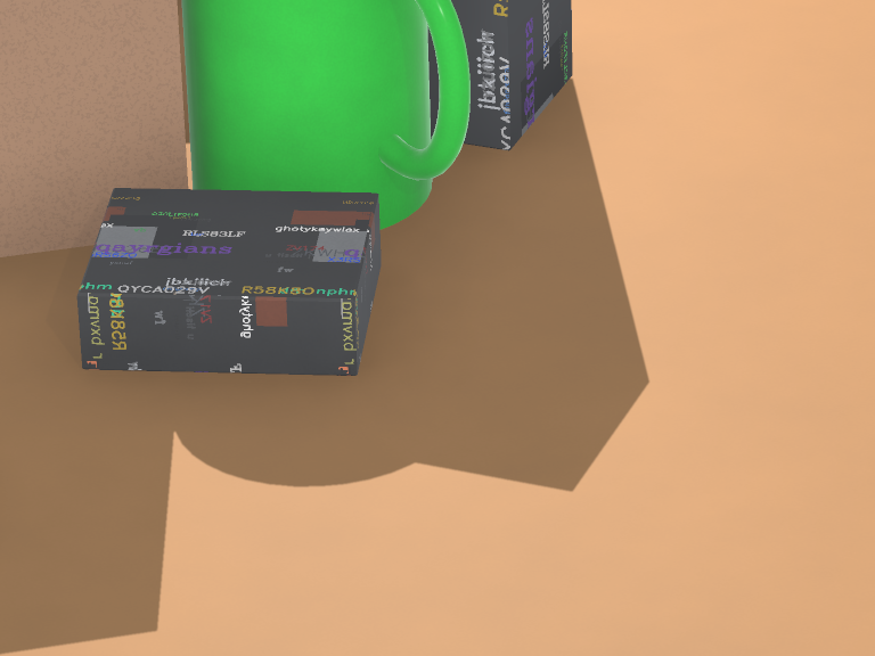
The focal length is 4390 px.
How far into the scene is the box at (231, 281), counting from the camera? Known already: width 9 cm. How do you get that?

Real size ≈ 9.0 cm (given)
Edge pixels: (84, 278), (376, 284)
Size in pixels = √((376 - 84)² + (284 - 278)²) = 292 px
Distance from the camera = focal length × real size / size in pixels = 4390 × 9.0 / 292 = 135.3 cm
